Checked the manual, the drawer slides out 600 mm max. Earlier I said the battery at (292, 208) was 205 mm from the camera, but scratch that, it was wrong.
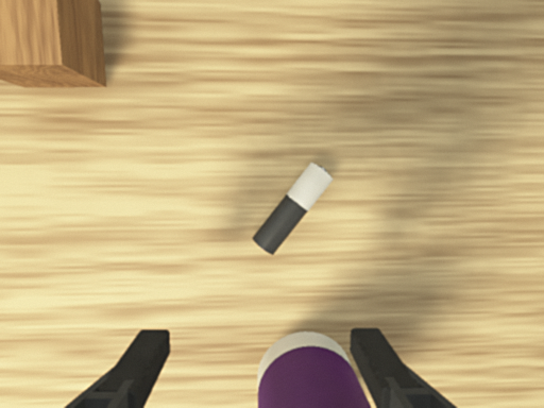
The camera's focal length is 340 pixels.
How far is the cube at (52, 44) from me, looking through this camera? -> 129 mm
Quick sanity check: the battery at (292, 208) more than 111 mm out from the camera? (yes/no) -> yes
